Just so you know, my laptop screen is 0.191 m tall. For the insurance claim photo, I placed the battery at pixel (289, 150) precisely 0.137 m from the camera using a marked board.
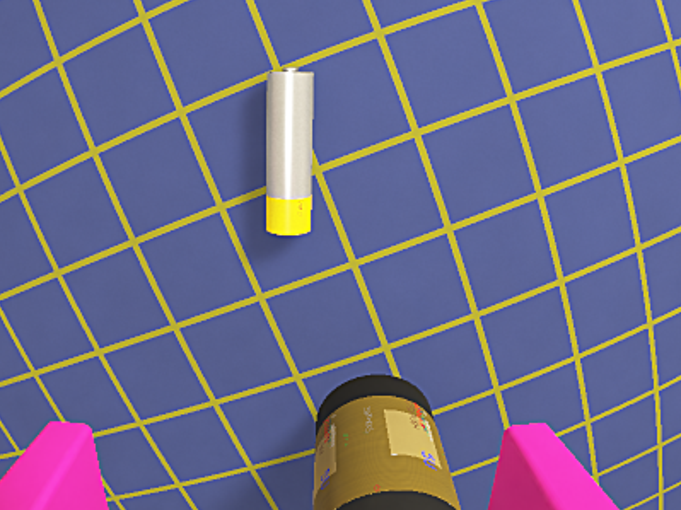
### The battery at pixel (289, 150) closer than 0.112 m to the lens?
no

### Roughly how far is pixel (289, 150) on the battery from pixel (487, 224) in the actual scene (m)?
0.061

